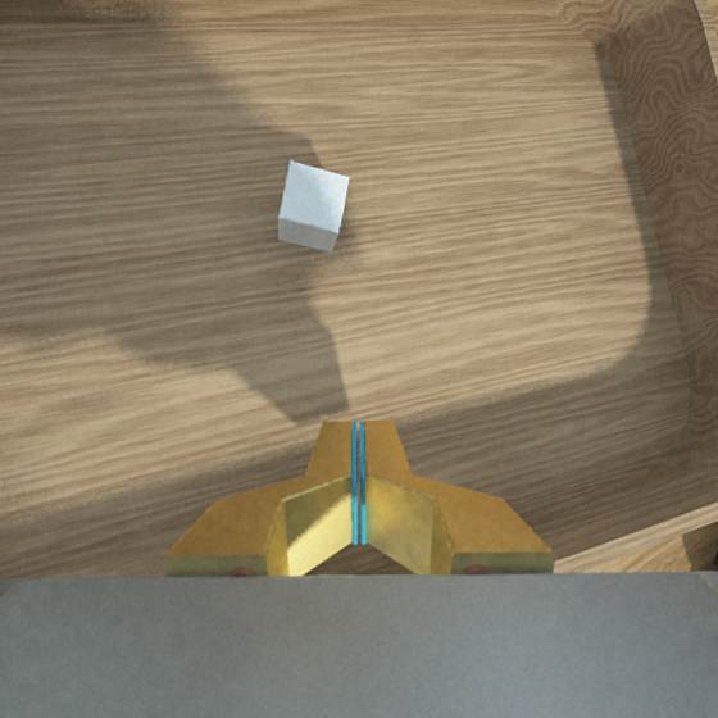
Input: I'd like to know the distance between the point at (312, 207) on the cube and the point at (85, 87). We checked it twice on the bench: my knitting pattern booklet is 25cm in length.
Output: 8cm
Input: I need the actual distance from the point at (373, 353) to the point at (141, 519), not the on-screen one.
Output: 9cm
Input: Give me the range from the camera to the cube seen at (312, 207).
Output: 12cm
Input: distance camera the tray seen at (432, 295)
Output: 14cm
